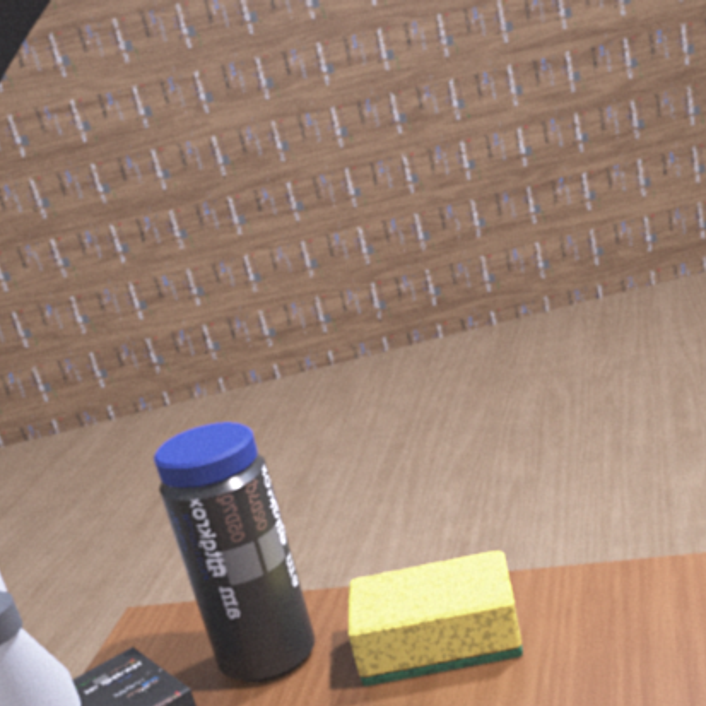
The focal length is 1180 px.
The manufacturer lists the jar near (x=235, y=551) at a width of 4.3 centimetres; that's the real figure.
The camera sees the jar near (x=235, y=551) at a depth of 48.3 centimetres.
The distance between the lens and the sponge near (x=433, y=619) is 48.3 centimetres.
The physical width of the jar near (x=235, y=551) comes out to 4.3 centimetres.
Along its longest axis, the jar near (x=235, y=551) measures 11.2 centimetres.
